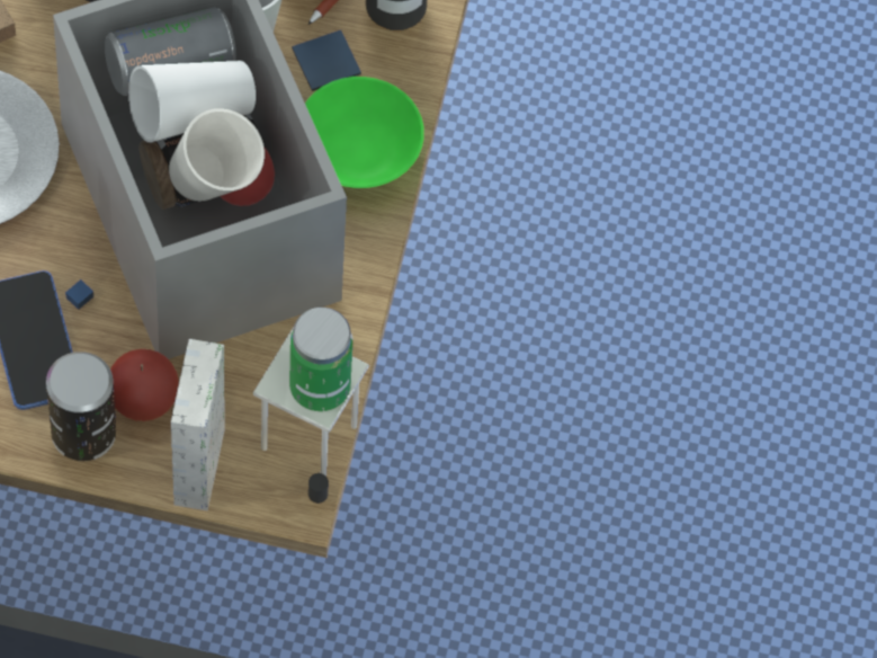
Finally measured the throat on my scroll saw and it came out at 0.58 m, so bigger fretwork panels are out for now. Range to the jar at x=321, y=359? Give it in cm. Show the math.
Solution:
Physical span ~ 5.9 cm
Edges: (289, 357), (351, 360)
Apparent span = sqrt((351 - 289)**2 + (360 - 357)**2) = 62 px
Focal length ~ 4080 px
Distance = focal length * physical span / apparent span = 4080 * 5.9 / 62 = 388.3 cm
